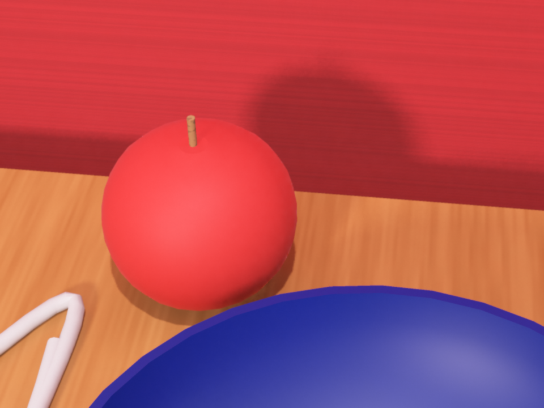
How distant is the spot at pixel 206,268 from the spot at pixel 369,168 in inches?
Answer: 6.1
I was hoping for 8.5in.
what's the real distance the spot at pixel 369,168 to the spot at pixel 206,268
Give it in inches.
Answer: 6.1
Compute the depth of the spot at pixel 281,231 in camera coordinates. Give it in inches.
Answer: 12.9
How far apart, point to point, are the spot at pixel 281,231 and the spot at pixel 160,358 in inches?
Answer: 2.4
